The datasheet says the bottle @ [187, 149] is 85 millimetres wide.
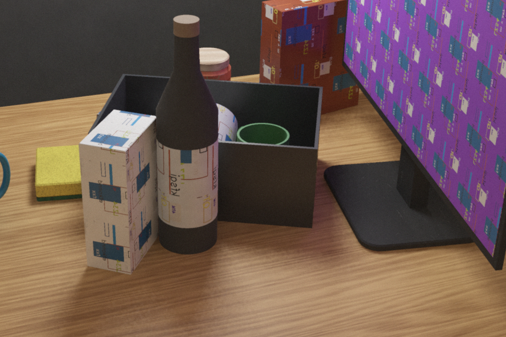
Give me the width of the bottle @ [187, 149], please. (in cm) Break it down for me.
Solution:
Physical size = 8.5 cm (as stated)
Answer: 8.5 cm
